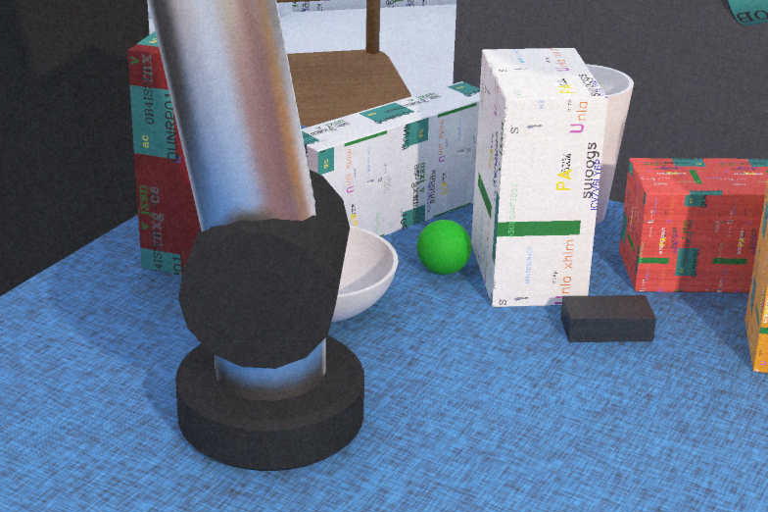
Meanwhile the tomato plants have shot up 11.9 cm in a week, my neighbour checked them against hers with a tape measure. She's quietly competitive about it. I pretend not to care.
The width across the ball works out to 3.9 cm.
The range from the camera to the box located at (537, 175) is 89.5 cm.
